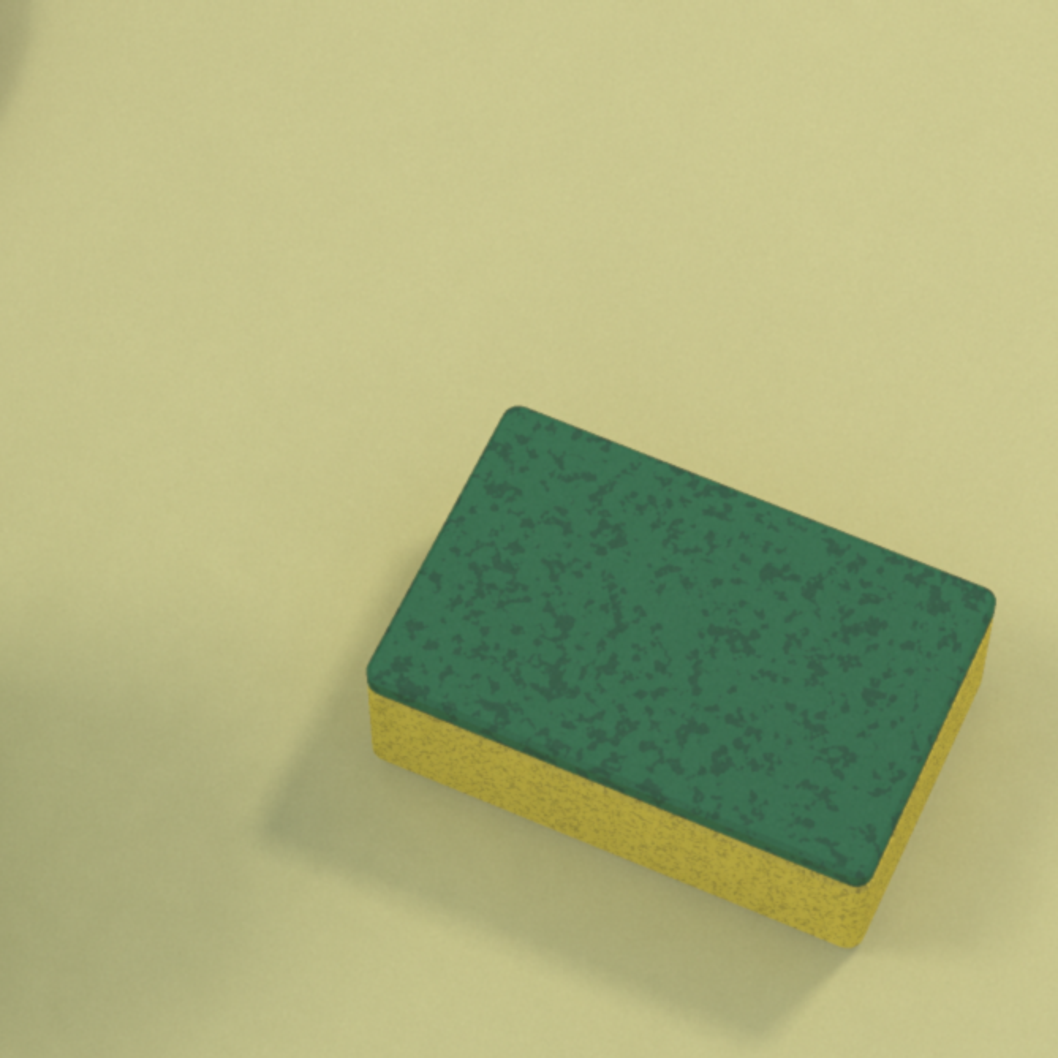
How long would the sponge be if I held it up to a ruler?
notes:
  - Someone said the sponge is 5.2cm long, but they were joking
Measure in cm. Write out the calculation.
Depth: about 84.4 cm
Opposite edges: (421, 566), (936, 776)
Size in the image = sqrt((936 - 421)^2 + (776 - 566)^2) = 556 px
Focal length: about 4320 px
True size = depth * size in the image / focal length = 84.4 * 556 / 4320 = 10.9 cm
